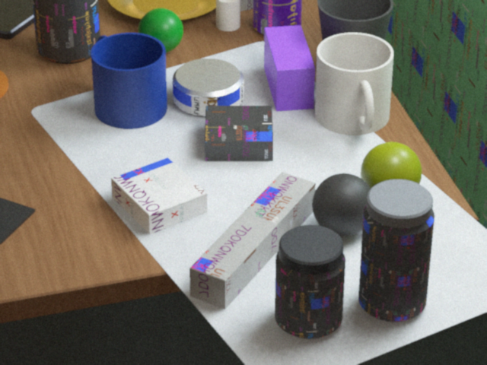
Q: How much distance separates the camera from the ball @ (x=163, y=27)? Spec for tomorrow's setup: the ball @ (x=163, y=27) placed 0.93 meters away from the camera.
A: The camera sees the ball @ (x=163, y=27) at a depth of 1.89 meters.
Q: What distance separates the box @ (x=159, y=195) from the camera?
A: The box @ (x=159, y=195) sits 1.64 meters from the camera.
